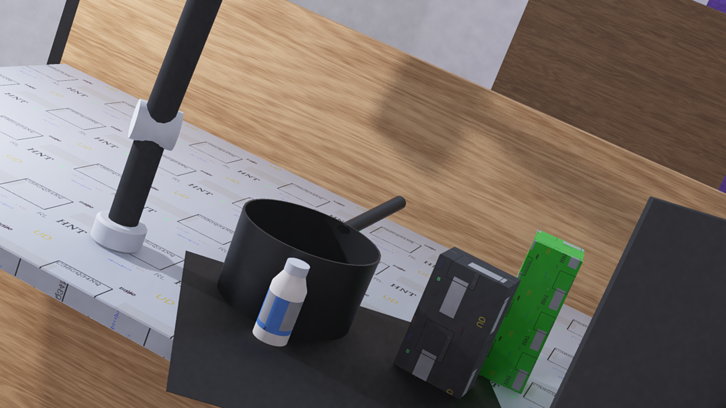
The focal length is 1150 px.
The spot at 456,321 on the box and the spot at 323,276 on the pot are 18cm apart.
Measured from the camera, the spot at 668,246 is 122cm away.
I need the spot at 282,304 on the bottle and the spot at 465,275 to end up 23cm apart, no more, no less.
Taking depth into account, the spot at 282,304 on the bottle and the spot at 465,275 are 24cm apart.
